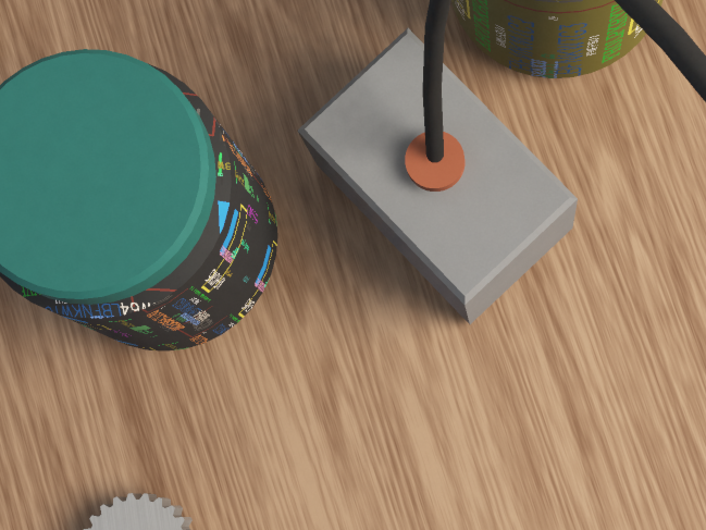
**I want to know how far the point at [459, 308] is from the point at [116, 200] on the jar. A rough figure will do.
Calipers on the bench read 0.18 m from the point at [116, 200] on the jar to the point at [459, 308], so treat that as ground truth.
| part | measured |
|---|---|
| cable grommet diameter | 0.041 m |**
0.18 m.

